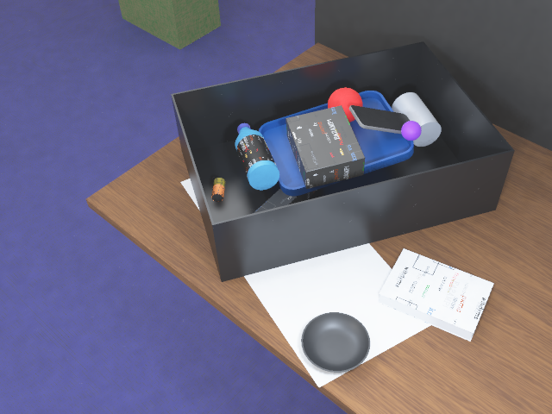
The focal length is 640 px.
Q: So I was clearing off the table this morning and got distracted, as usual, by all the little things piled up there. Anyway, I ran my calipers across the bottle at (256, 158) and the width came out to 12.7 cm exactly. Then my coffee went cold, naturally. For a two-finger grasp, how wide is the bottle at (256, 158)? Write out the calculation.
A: Physical span ≈ 12.7 cm, as given
There's nothing to calculate: the width is 12.7 cm.
